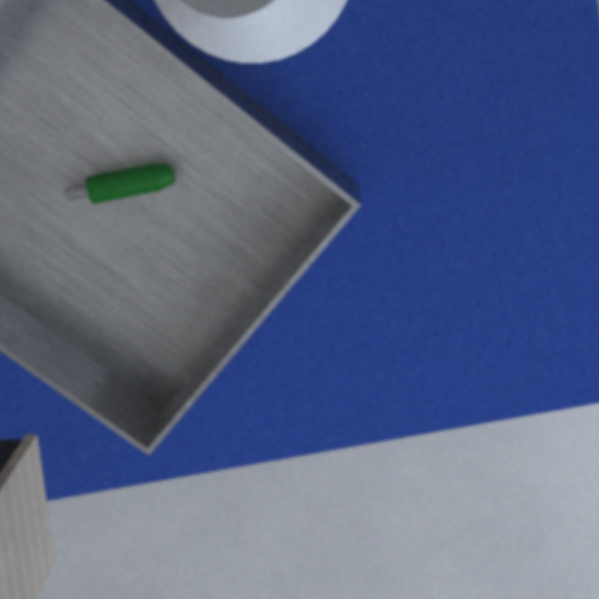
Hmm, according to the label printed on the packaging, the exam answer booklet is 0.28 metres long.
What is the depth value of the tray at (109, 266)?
About 0.404 metres
